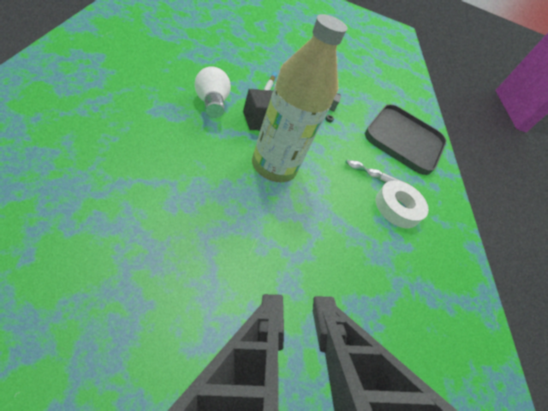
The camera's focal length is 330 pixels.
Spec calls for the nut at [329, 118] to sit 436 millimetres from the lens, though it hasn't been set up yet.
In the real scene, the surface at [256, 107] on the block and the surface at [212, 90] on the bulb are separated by 64 millimetres, point to point.
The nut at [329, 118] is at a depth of 539 millimetres.
